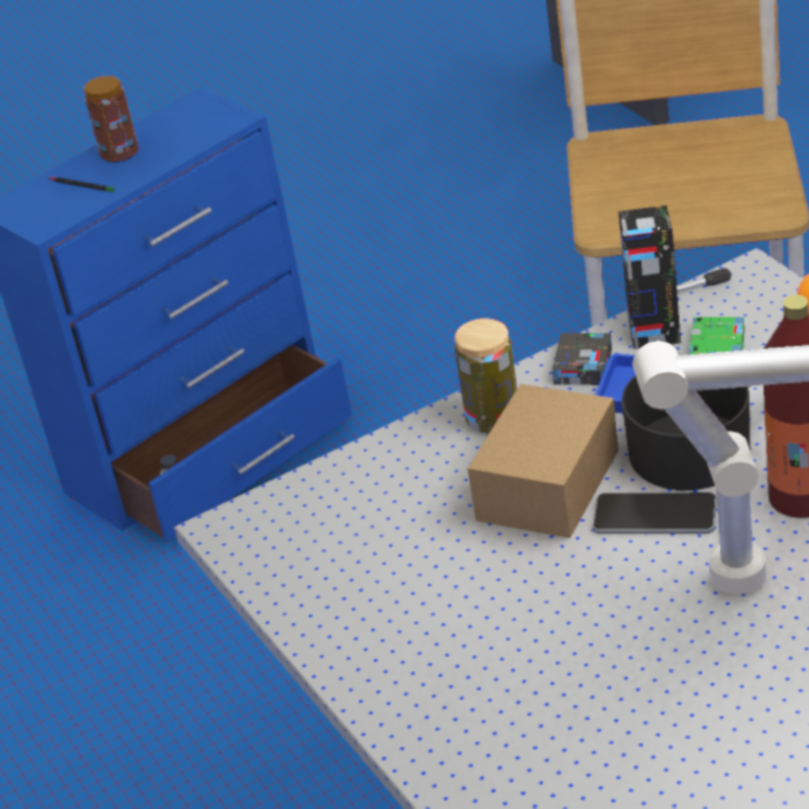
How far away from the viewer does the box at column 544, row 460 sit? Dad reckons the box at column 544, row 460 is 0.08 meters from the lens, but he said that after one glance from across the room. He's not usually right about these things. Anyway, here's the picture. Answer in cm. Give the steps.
Real size ≈ 17.6 cm
Edges: (480, 447), (606, 471)
Apparent size = √((606 − 480)² + (471 − 447)²) = 128 px
Focal length ≈ 2100 px
Depth = focal length × real size ÷ apparent size = 2100 × 17.6 ÷ 128 = 288.8 cm
